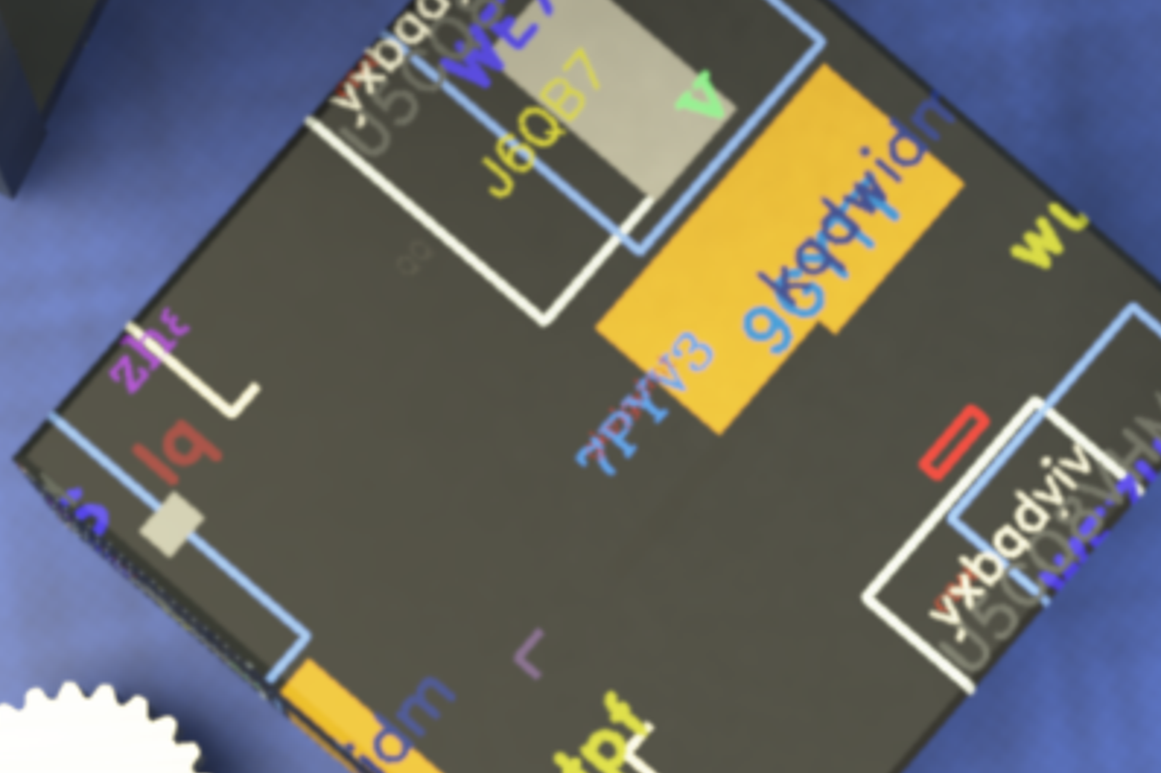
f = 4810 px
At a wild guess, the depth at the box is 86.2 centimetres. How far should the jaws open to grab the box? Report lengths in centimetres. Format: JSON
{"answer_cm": 6.3}

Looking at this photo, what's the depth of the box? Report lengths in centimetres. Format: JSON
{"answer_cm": 34.5}

